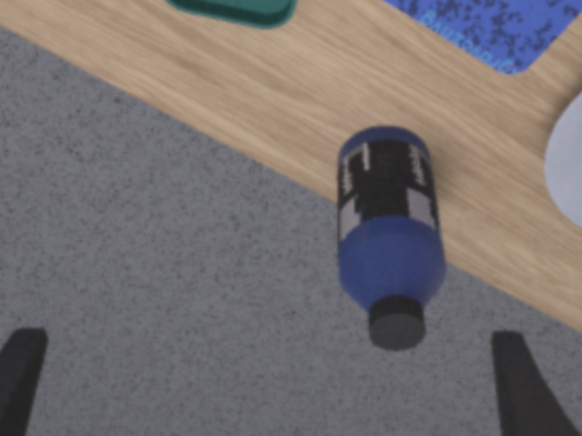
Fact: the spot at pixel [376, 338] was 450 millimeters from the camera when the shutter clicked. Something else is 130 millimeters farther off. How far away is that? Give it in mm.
580 millimeters
